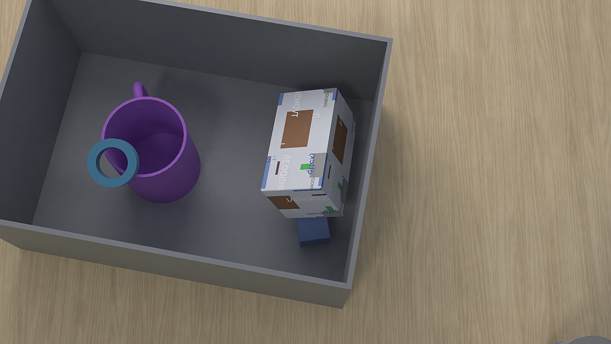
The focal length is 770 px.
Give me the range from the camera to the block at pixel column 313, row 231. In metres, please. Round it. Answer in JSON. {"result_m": 0.86}
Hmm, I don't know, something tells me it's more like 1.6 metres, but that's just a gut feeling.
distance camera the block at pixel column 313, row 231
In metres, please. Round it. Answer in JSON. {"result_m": 0.86}
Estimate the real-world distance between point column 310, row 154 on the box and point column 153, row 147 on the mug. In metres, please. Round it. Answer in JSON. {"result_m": 0.22}
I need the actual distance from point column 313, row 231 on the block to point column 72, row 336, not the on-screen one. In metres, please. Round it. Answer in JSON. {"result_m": 0.3}
